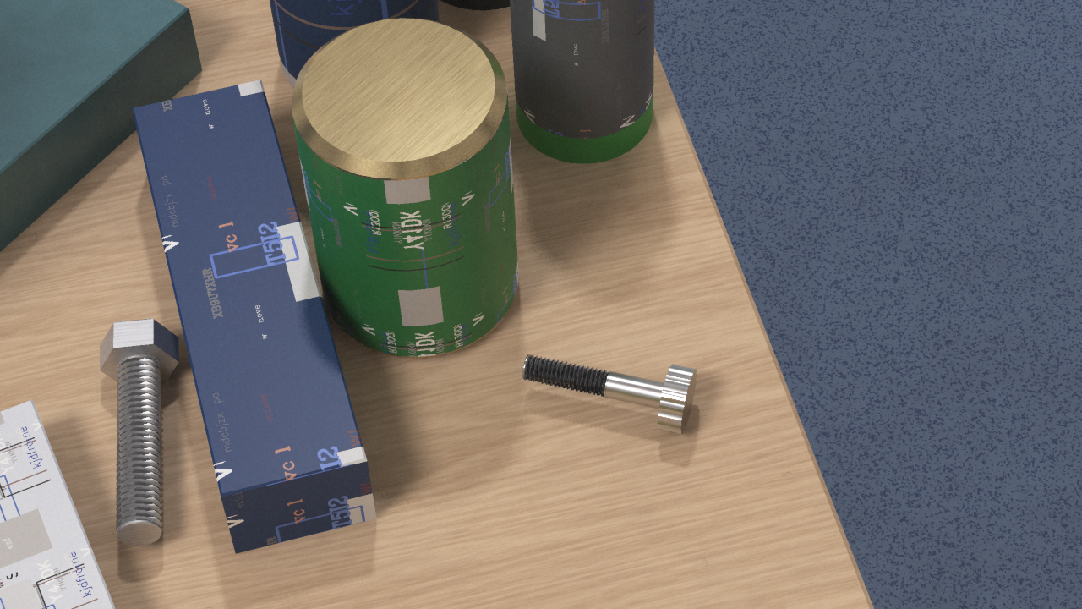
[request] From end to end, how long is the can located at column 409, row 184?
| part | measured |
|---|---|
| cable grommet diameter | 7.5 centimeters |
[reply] 12.6 centimeters
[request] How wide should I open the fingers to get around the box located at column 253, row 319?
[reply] 5 centimeters
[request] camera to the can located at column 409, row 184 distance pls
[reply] 77.4 centimeters
